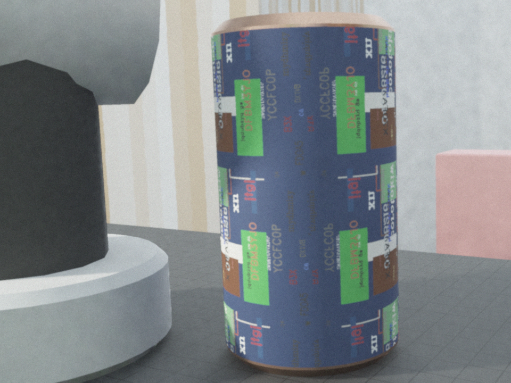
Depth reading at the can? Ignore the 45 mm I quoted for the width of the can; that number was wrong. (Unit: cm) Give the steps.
Actual size ≈ 6.3 cm
Edges: (218, 195), (396, 193)
Size in the image = √((396 - 218)² + (195 - 193)²) = 178 px
Focal length ≈ 680 px
Depth = focal length × actual size / size in the image = 680 × 6.3 / 178 = 24.1 cm
